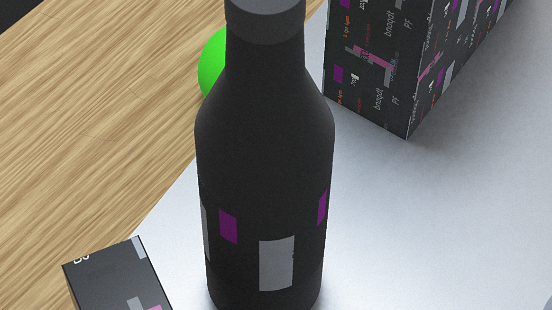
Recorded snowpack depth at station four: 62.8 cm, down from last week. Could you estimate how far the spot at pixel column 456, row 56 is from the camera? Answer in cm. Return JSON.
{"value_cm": 66.1}
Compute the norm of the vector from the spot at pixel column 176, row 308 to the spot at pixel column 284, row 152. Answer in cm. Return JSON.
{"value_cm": 16.4}
